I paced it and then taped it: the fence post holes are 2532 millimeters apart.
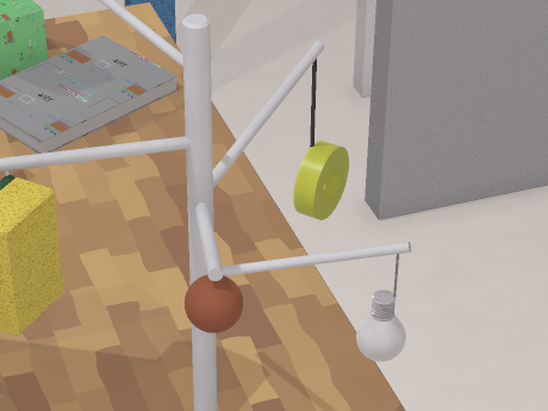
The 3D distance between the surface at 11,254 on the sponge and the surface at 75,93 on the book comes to 826 millimeters.
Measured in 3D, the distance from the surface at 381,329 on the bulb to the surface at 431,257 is 1747 millimeters.
